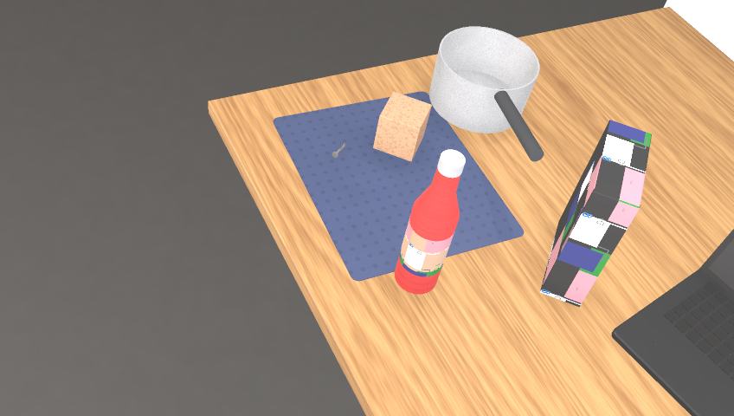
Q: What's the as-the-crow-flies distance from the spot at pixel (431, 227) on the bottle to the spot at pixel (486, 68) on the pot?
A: Somewhere around 53.6 cm.
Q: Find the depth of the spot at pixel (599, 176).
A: Estimated at 93.9 cm.
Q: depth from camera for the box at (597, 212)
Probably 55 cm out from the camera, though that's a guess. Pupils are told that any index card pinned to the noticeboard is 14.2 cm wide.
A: Looks like 94 cm.
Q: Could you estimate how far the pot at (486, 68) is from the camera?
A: Its depth is about 137.9 cm.
